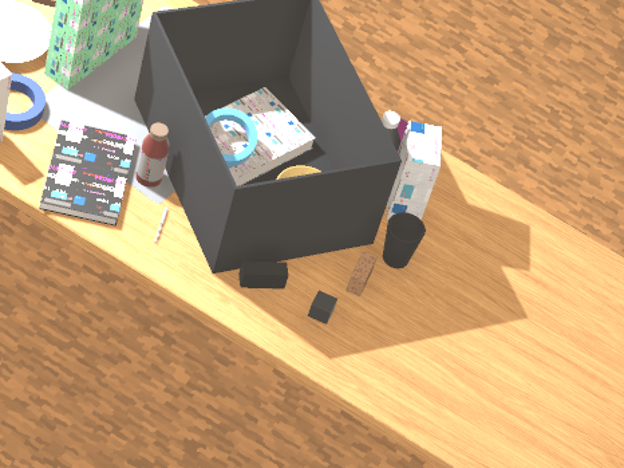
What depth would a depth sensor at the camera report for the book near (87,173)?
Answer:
approx. 4.08 m
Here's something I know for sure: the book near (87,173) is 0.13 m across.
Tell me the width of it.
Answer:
0.13 m
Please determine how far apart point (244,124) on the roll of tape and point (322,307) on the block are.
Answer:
approx. 0.39 m
